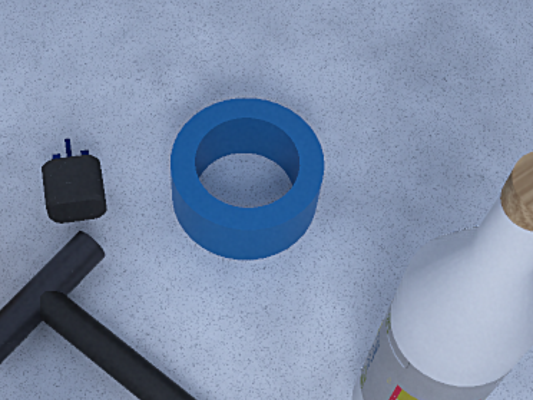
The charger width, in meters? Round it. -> ~0.04 meters
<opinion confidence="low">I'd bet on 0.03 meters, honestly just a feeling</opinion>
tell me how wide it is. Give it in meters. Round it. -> ~0.04 meters
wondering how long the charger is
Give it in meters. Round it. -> ~0.06 meters
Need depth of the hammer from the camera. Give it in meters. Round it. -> ~0.65 meters
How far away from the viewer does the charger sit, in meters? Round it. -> ~0.7 meters
